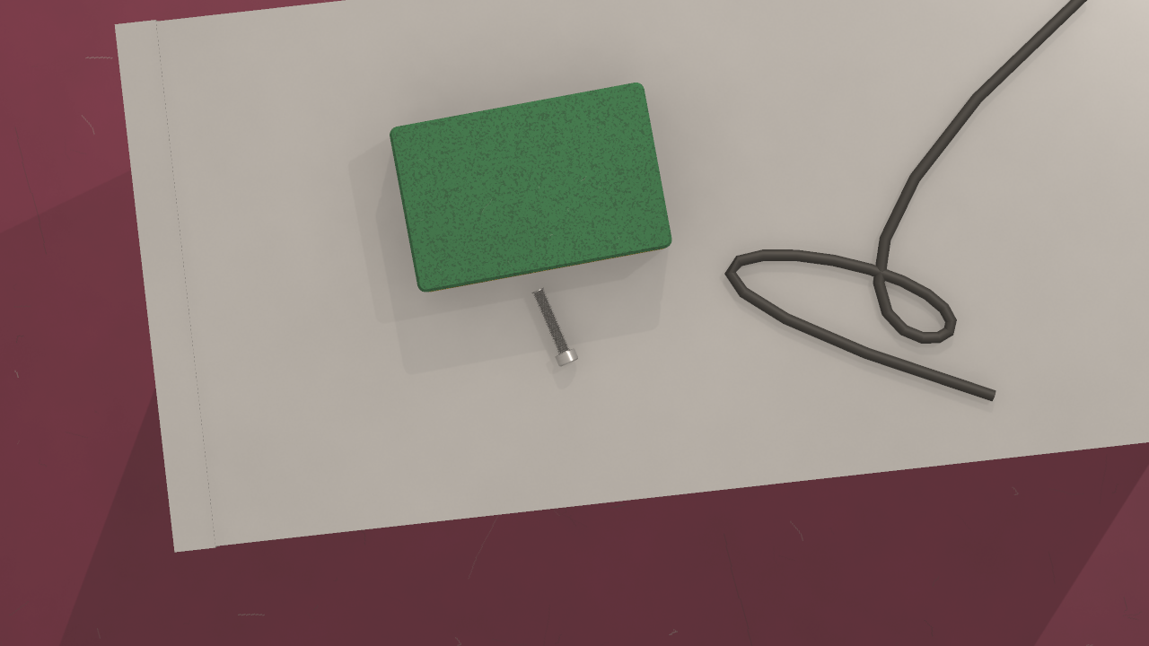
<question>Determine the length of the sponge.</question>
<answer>Approximately 3.6 inches.</answer>
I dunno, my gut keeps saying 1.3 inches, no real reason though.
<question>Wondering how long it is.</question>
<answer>Approximately 3.6 inches.</answer>
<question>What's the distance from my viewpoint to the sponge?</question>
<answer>Approximately 35.4 inches.</answer>
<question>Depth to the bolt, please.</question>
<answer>Approximately 36.2 inches.</answer>
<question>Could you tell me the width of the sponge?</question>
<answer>Approximately 2.4 inches.</answer>
